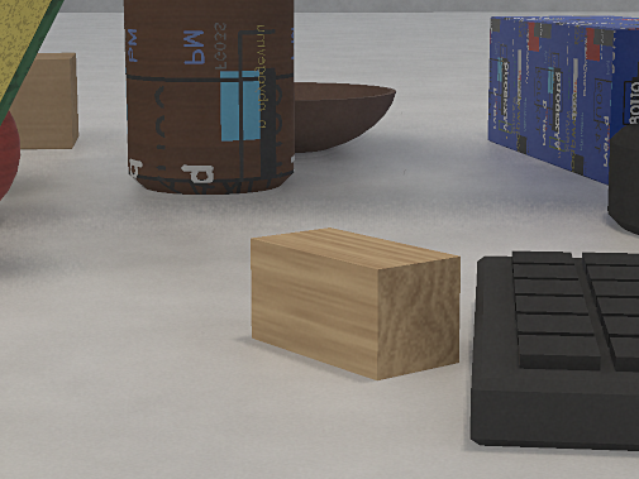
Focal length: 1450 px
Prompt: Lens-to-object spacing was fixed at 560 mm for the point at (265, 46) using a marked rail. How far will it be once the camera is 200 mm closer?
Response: That comes to 360 mm.

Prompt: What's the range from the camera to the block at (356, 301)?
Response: 310 mm from the camera.

